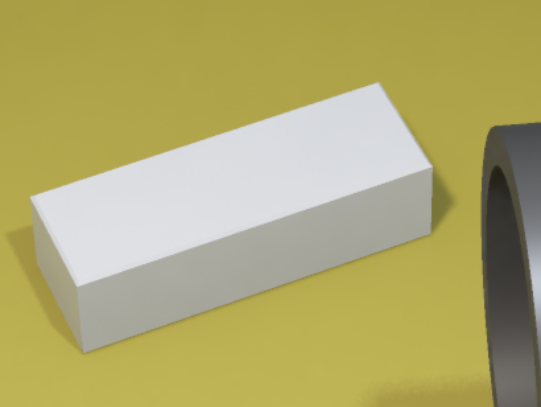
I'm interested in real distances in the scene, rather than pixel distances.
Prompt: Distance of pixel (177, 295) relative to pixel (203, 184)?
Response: Roughly 0.03 meters

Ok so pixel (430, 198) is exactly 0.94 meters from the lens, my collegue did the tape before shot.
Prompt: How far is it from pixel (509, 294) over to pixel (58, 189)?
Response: Roughly 0.18 meters

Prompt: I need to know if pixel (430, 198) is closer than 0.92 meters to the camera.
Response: No

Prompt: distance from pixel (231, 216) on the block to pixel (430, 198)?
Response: Roughly 0.06 meters

